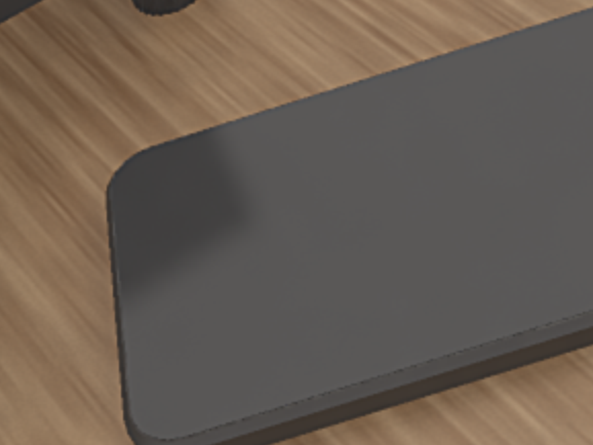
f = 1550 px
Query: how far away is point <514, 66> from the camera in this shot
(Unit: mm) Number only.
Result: 304
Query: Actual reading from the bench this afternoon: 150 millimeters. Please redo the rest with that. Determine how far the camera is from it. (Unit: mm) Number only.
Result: 150
